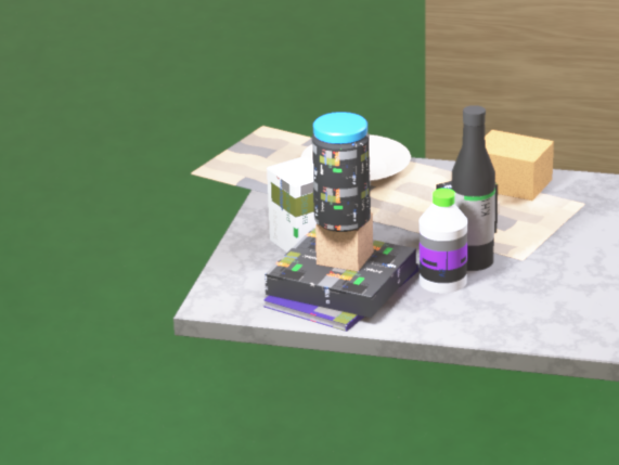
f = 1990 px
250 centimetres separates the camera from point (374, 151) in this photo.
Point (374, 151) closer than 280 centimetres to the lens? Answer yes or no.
Yes

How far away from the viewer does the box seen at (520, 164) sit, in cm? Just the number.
237

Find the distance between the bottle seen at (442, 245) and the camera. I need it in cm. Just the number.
216

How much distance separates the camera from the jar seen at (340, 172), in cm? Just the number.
210

